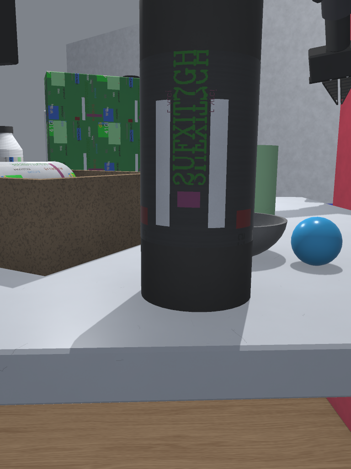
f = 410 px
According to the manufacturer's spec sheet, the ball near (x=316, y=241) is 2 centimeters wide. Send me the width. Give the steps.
Real size ≈ 2.0 cm (as stated)
So the width is 2.0 cm.
